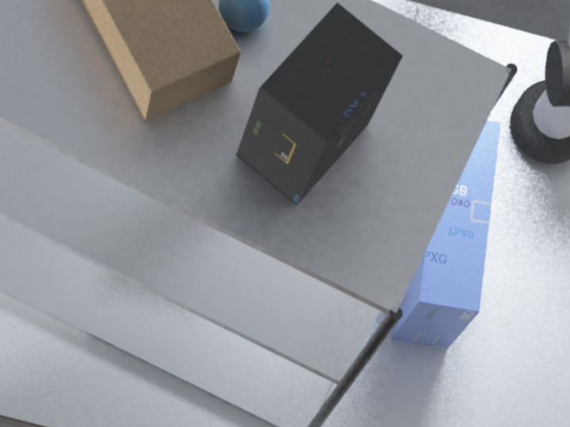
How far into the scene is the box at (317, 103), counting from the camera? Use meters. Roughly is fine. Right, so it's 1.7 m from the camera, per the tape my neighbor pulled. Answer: 1.7 m
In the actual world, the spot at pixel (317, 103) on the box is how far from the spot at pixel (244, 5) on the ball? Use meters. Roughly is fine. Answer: 0.2 m
